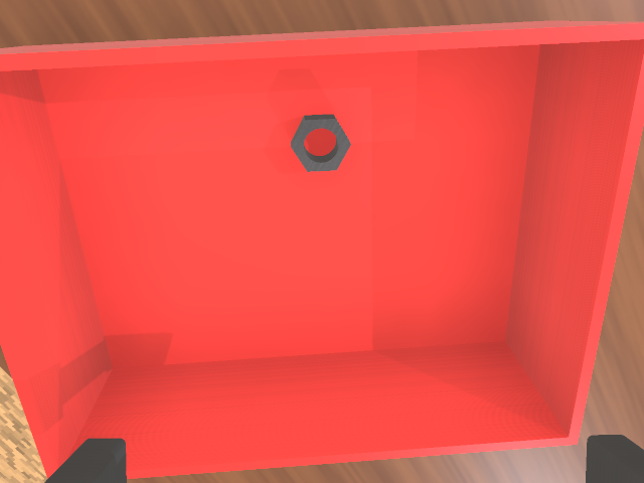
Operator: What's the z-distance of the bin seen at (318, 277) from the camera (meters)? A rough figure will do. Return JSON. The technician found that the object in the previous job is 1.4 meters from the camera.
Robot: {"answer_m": 0.22}
